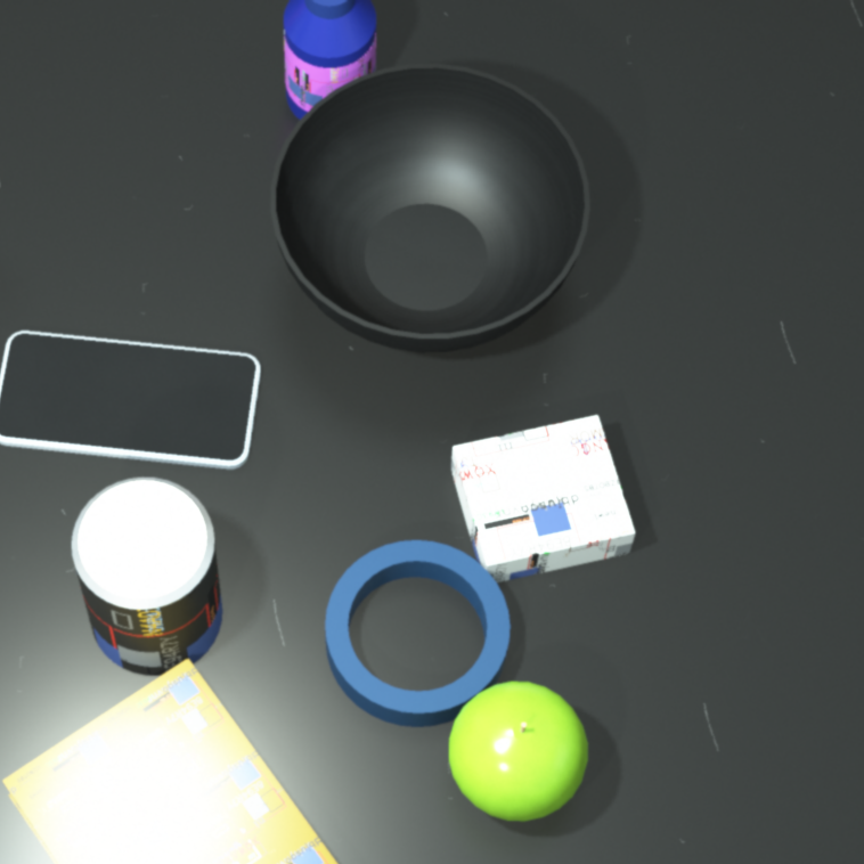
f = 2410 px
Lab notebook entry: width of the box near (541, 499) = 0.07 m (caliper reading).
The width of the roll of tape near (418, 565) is 0.08 m.
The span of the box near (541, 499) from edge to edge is 0.07 m.
